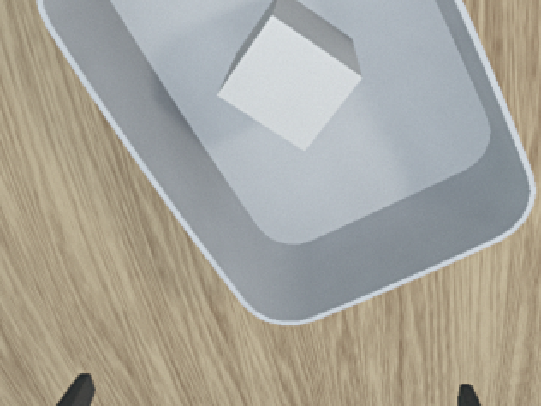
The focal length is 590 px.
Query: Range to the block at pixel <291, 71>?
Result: 10.4in.
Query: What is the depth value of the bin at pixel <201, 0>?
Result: 12.7in.
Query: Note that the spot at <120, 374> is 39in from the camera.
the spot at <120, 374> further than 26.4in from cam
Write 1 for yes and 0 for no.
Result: 1
